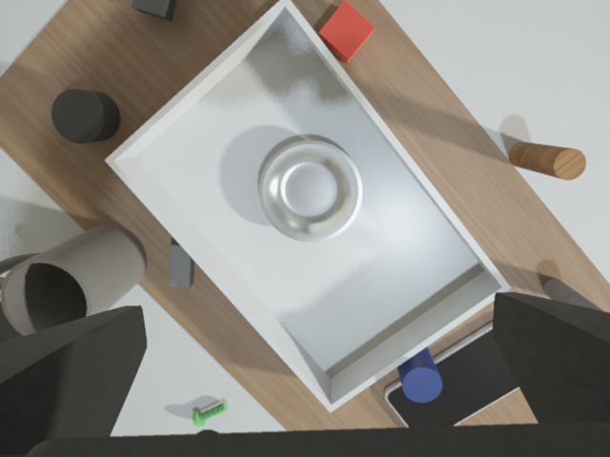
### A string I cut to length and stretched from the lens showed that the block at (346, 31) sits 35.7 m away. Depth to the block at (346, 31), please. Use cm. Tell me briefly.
That 35.7 m doesn't fit this picture. I'd estimate 35.7cm.

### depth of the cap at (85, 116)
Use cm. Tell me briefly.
Somewhere near 37.9cm.

